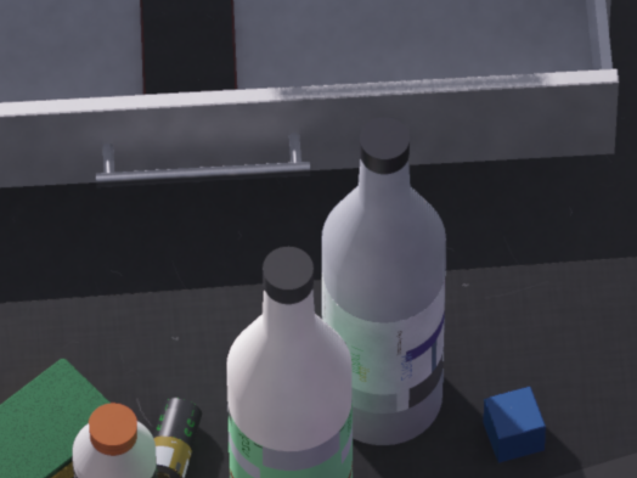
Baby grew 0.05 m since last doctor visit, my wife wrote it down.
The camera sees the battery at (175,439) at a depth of 4.4 m.
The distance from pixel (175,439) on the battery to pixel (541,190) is 1.08 m.
